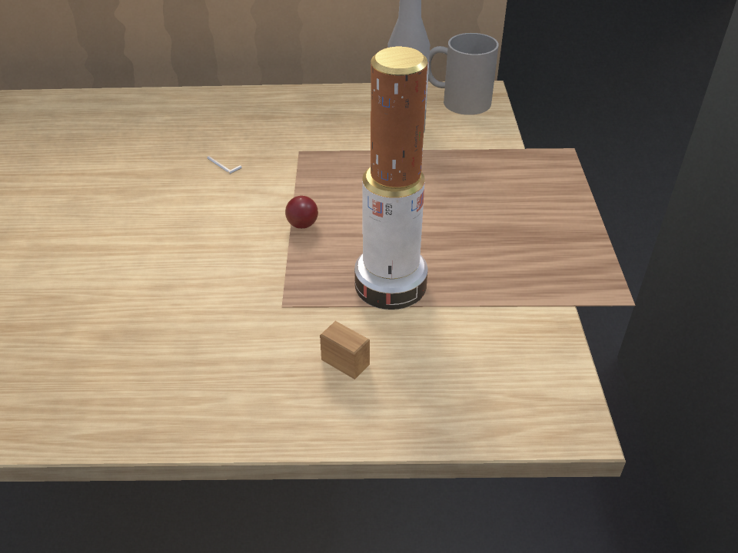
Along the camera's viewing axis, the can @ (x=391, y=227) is 79.8 centimetres out.
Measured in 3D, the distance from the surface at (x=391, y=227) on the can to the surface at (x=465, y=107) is 45.9 centimetres.
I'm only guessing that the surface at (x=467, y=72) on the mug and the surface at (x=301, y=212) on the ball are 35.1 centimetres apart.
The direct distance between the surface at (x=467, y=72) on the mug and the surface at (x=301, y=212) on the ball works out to 38.3 centimetres.
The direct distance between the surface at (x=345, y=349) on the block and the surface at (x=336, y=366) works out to 3.8 centimetres.
